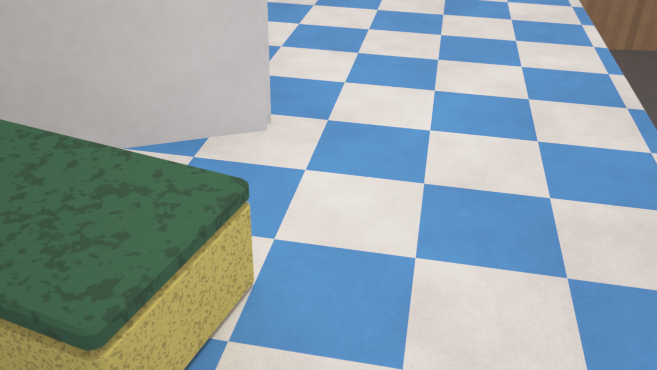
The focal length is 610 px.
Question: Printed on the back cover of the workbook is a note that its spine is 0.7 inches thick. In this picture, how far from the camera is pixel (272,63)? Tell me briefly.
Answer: The distance between the lens and pixel (272,63) is 13.8 inches.

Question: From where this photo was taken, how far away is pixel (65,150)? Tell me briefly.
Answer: The depth of pixel (65,150) is 7.1 inches.

